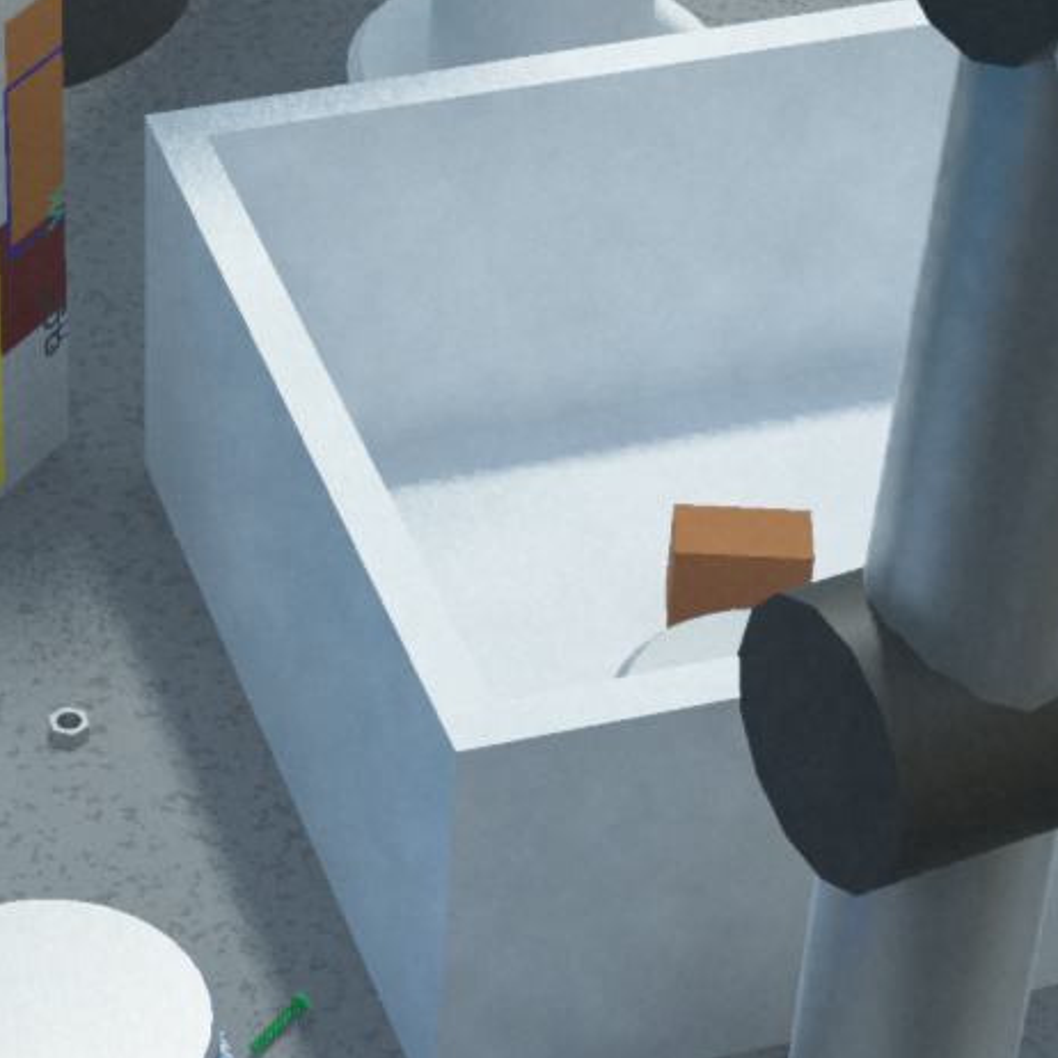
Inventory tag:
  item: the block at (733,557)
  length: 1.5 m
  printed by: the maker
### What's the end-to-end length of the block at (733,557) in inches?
It looks closer to 1.5 in, so I'd double-check that 1.5 m.

